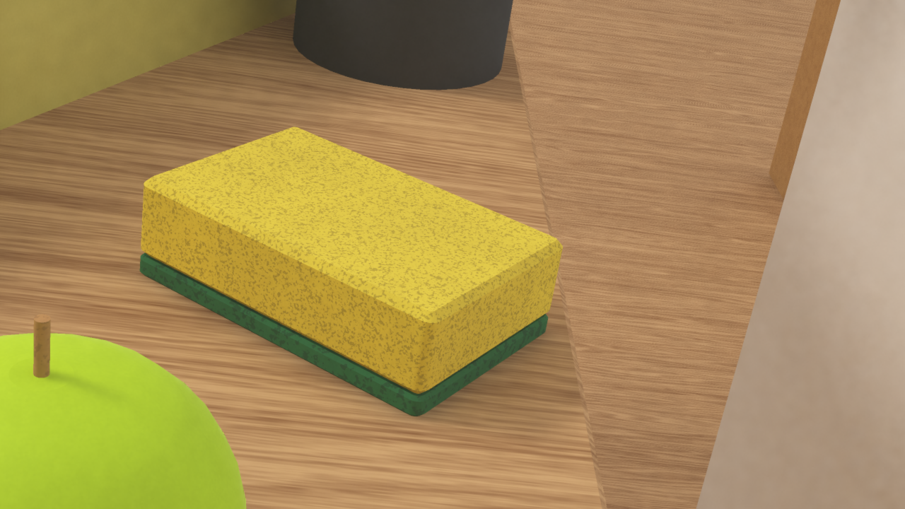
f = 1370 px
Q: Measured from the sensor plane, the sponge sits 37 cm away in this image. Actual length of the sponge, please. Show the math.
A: Depth ≈ 37.0 cm (from the question)
Opposite edges: (145, 182), (525, 344)
Size in the image = √((525 − 145)² + (344 − 182)²) = 413 px
True size = depth × size in the image / focal length = 37.0 × 413 / 1370 = 11.2 cm
